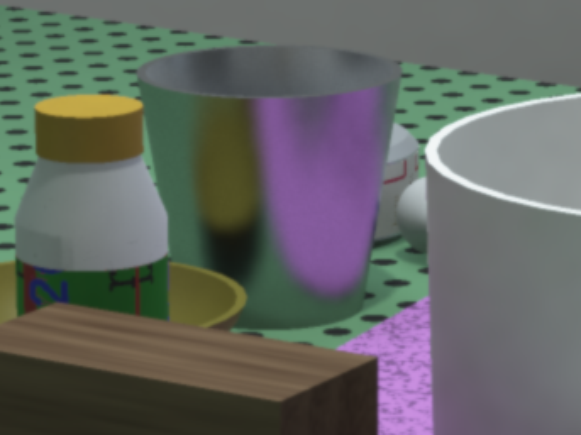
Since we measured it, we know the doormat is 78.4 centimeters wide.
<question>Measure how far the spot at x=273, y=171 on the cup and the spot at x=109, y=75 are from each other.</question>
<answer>42.7 centimeters</answer>
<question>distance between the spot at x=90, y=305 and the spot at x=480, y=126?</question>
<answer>12.2 centimeters</answer>
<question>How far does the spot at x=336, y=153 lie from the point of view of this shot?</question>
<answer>114.9 centimeters</answer>
